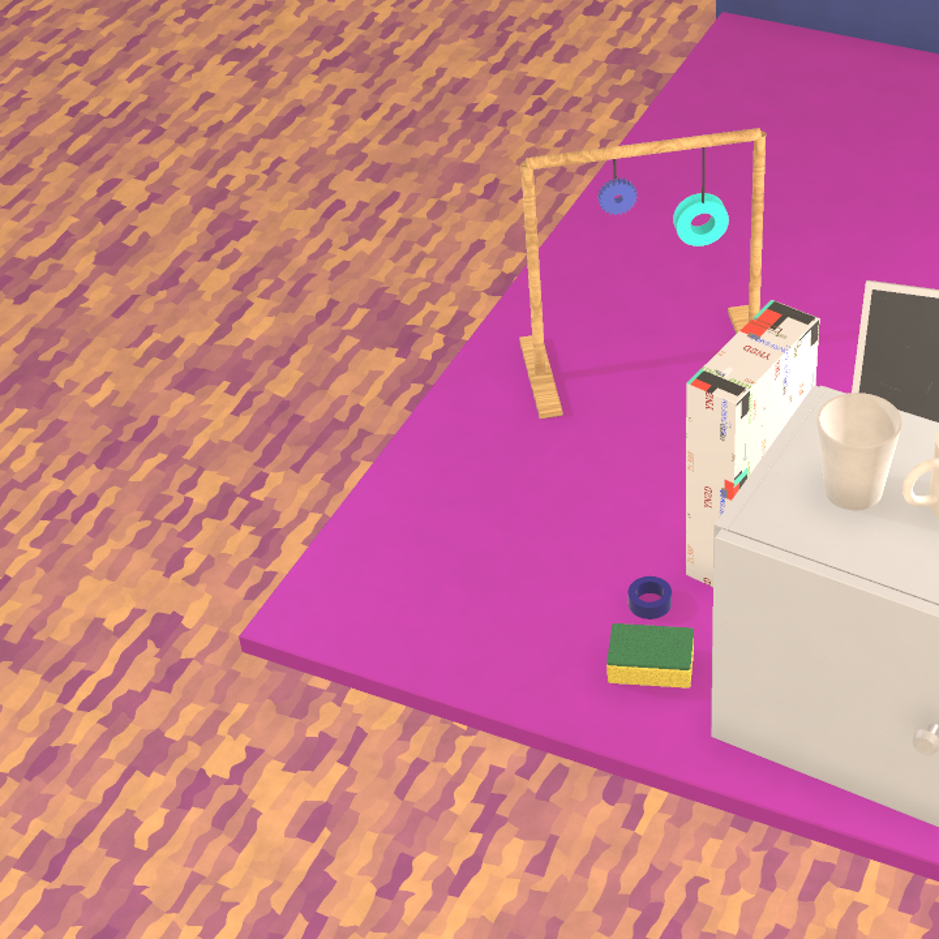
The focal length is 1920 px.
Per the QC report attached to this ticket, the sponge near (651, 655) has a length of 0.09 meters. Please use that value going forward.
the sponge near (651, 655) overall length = 0.09 meters
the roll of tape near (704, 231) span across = 0.06 meters
